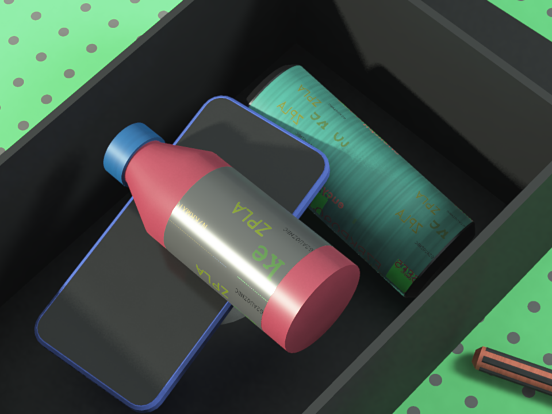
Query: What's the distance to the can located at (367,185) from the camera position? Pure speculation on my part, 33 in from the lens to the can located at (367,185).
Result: about 28.3 in
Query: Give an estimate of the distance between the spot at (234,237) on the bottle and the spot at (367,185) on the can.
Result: about 4 in
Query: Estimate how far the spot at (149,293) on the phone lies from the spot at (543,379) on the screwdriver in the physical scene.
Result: about 8.2 in
